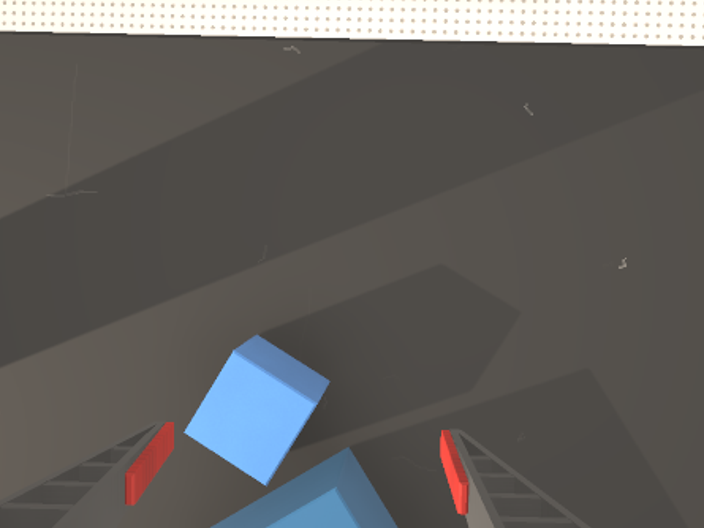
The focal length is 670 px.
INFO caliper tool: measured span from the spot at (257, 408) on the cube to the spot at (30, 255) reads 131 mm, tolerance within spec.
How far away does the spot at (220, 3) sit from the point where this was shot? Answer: ~982 mm
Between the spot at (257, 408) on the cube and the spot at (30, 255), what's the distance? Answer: 131 mm
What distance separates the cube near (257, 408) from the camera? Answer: ~255 mm
